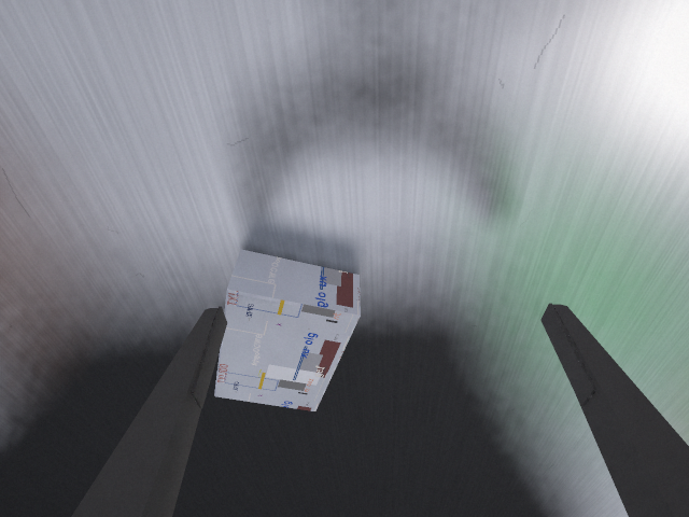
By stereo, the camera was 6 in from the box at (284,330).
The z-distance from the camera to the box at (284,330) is 6 in.
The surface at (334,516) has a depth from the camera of 15 in.
